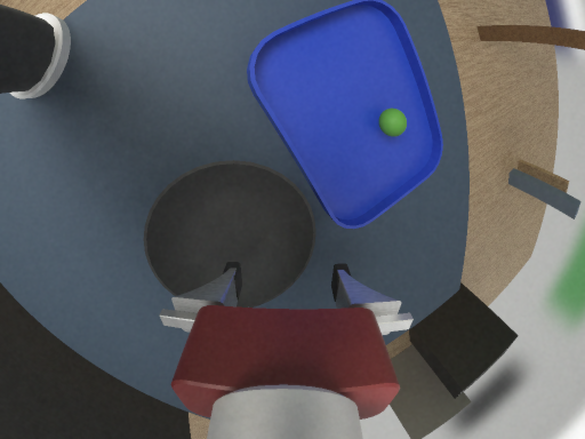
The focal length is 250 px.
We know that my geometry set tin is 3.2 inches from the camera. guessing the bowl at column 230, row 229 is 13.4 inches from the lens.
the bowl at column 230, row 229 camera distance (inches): 10.5
